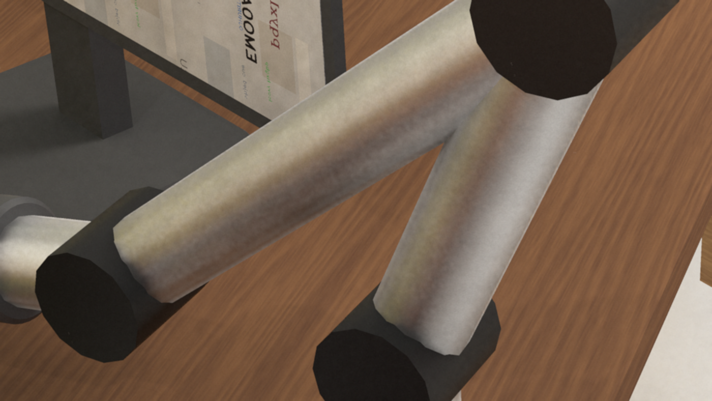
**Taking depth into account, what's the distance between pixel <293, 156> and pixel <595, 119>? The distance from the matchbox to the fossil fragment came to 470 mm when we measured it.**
543 mm

